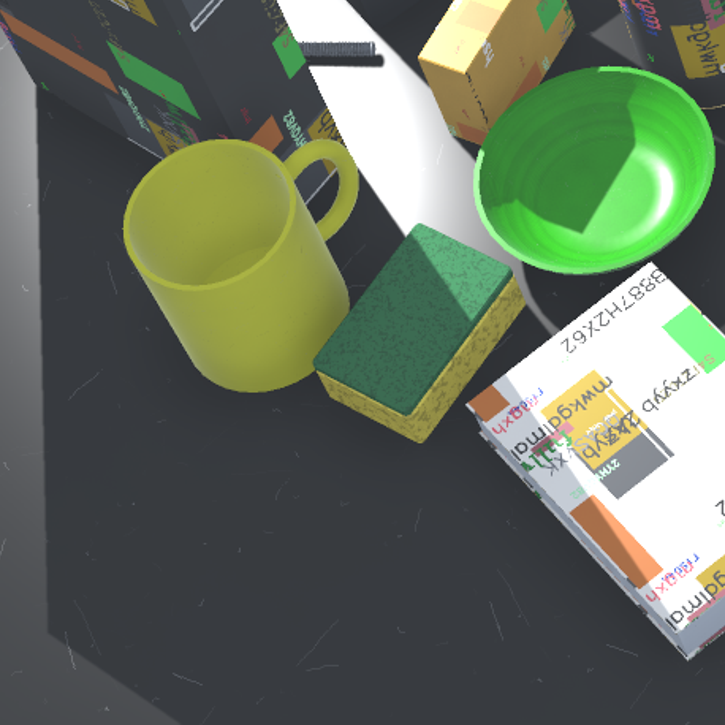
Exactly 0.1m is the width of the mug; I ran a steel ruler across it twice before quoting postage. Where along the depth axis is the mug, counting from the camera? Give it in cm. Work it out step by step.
Real size ≈ 10.0 cm (as stated)
Endpoints: (136, 265), (336, 265)
Size in the image = 336 − 136 = 200 px
Focal length ≈ 3680 px
Depth = focal length × real size ÷ size in the image = 3680 × 10.0 ÷ 200 = 184.0 cm
